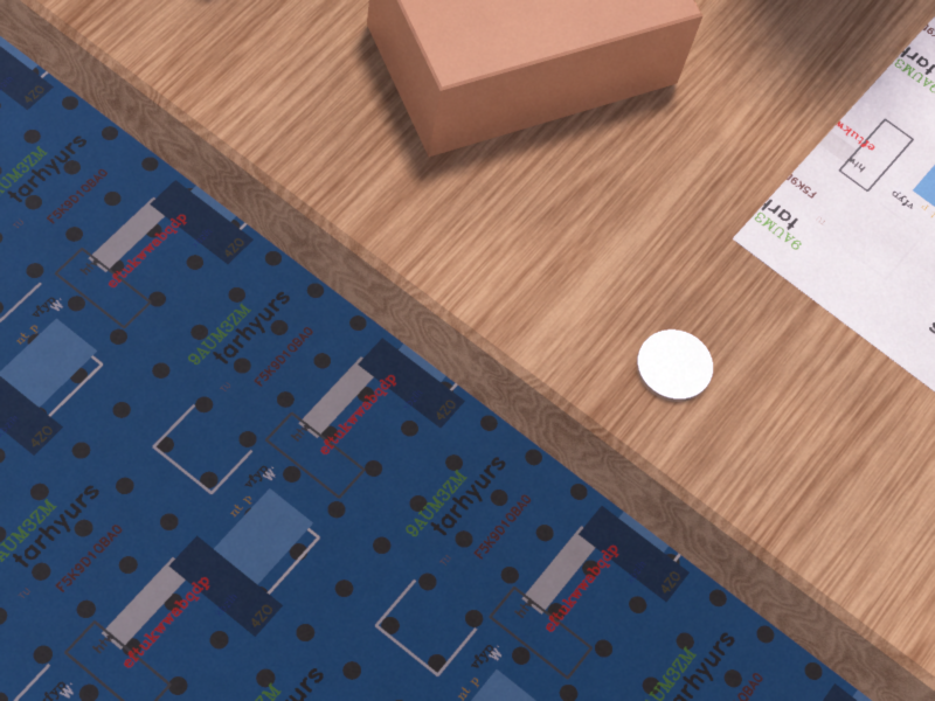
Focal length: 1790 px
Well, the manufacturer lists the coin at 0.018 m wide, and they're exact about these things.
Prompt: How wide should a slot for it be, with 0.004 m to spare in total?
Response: 0.022 m

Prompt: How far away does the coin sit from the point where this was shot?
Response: 0.427 m

